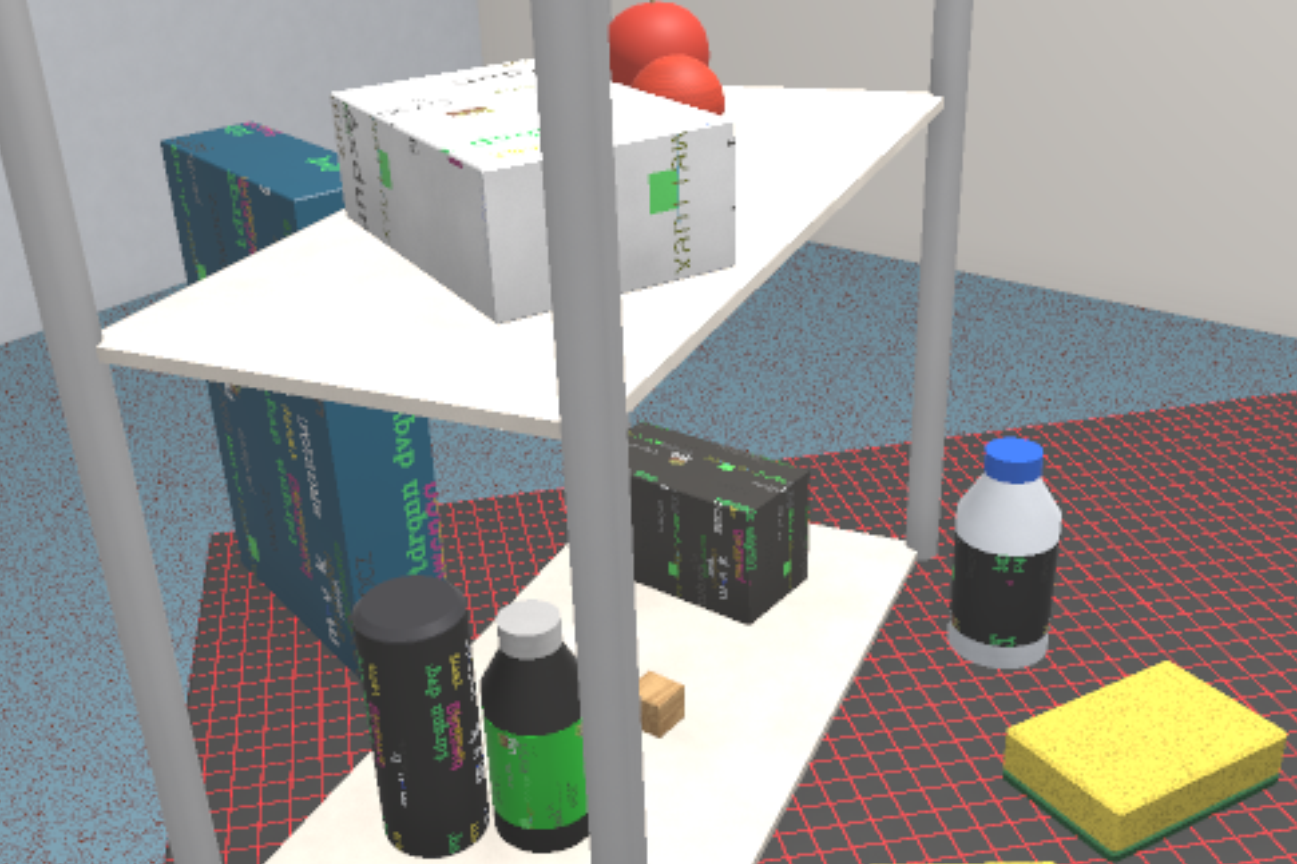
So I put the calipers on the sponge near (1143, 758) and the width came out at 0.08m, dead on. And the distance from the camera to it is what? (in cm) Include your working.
Actual size = 8.0 cm (as stated)
Edges: (1109, 685), (1180, 829)
Size in the image = √((1180 − 1109)² + (829 − 685)²) = 161 px
Focal length ≈ 1370 px
Depth = focal length × actual size / size in the image = 1370 × 8.0 / 161 = 68.1 cm
